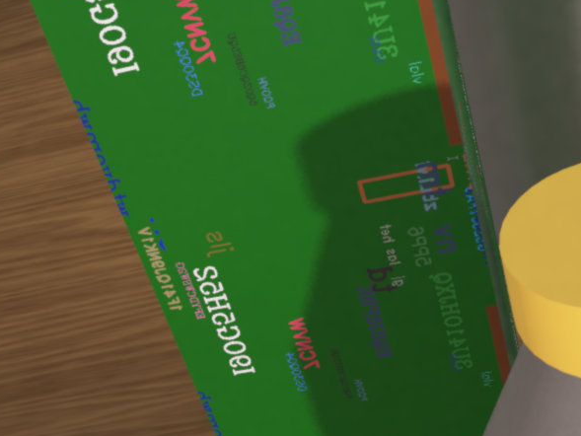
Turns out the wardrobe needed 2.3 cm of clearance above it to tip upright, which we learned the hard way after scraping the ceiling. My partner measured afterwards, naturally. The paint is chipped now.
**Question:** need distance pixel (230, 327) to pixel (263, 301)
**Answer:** ~1.1 cm

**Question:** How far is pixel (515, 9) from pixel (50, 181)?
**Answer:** That's roughly 153.9 cm.

